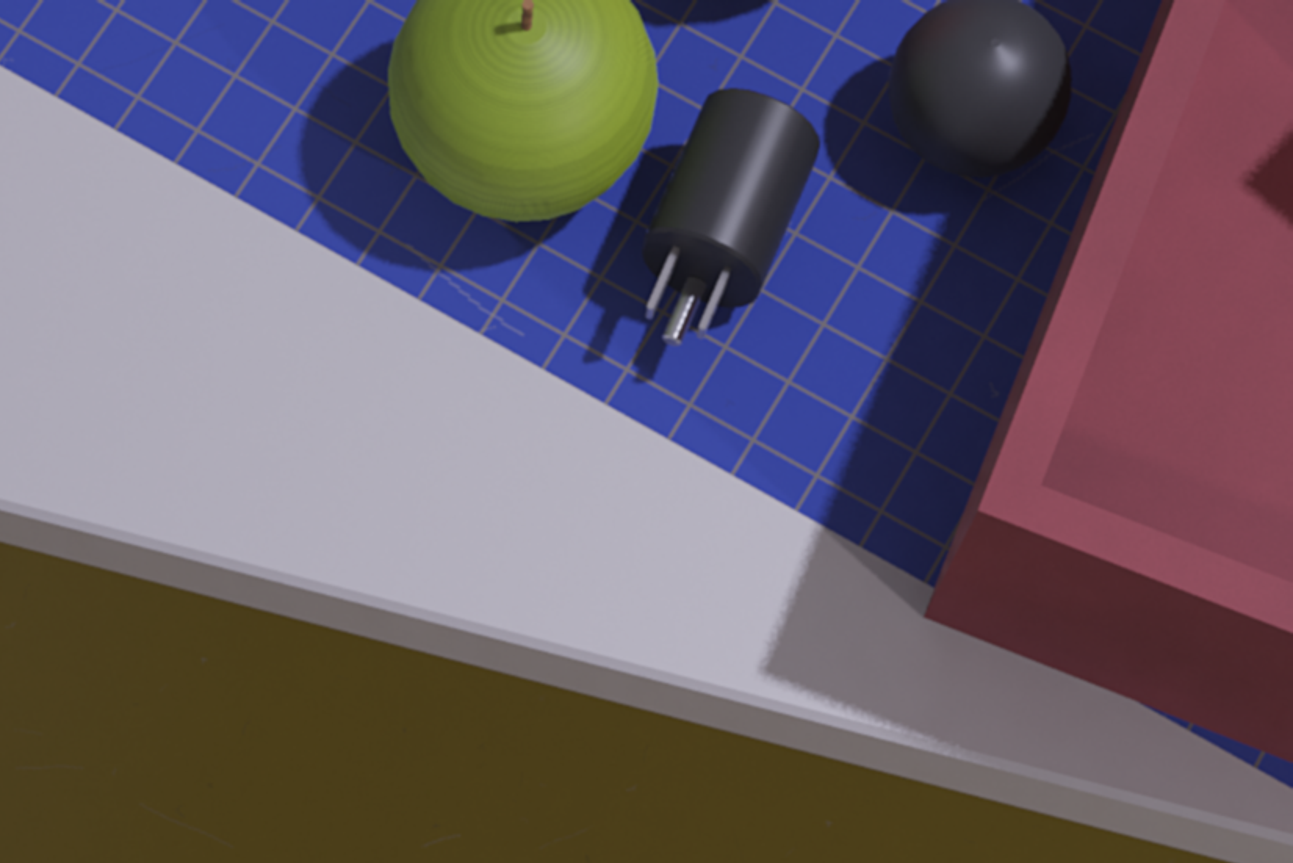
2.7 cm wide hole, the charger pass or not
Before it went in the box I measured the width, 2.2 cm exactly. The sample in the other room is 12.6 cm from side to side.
yes
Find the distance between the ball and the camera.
54.6 cm
